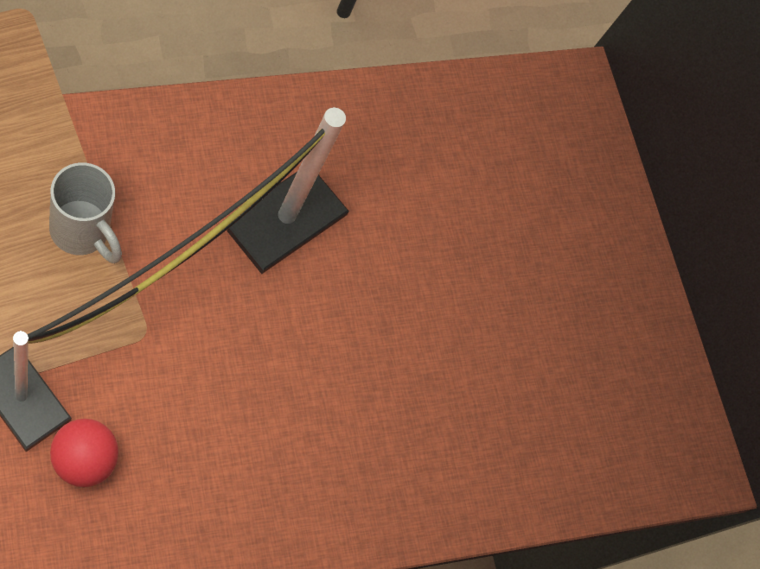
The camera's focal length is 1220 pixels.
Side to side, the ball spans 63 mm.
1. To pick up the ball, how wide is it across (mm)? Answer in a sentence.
For the ball, the width is 63 mm.
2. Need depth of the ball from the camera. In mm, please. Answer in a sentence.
Along the camera's viewing axis, the ball is 1132 mm out.
